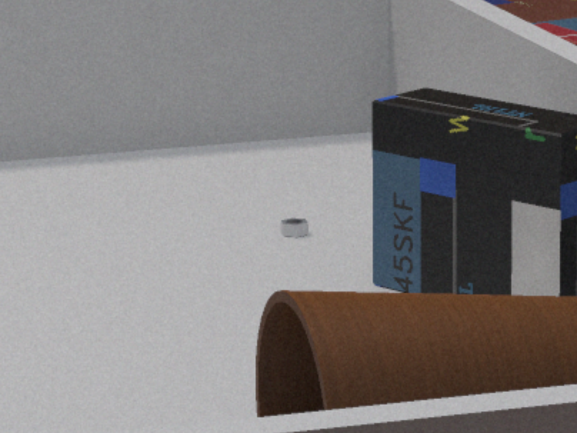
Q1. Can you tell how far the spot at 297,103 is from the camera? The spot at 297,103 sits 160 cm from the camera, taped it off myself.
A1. 160 cm

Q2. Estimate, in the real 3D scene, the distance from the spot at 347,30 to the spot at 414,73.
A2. 5.3 cm

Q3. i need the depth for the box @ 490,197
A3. 125.8 cm

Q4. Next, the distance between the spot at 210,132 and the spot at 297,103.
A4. 5.1 cm

